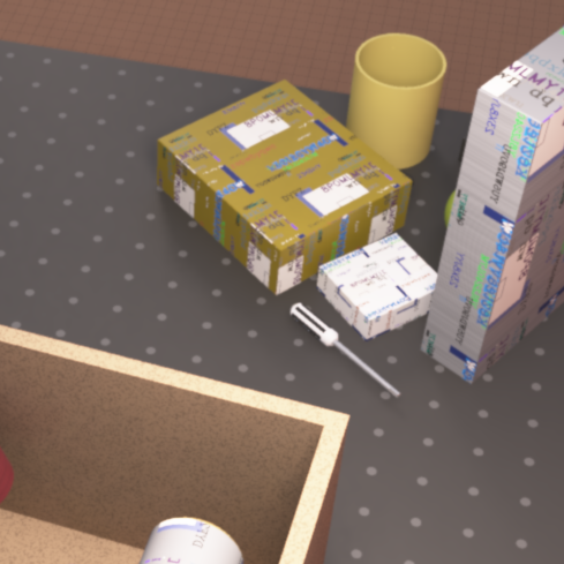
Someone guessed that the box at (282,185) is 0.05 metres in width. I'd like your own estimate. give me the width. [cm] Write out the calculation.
Depth ≈ 141.1 cm
Opposite edges: (211, 114), (356, 249)
Size in pixels = sqrt((356 - 211)^2 + (249 - 114)^2) = 198 px
Focal length ≈ 1440 px
Physical size = depth * size in pixels / focal length = 141.1 * 198 / 1440 = 19.4 cm
